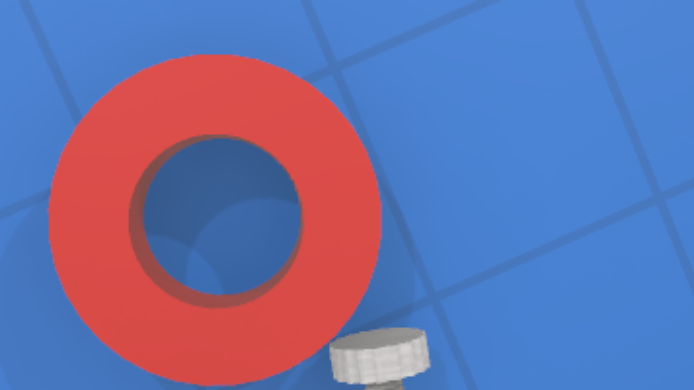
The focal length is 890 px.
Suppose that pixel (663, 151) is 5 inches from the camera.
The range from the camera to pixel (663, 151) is 5 inches.
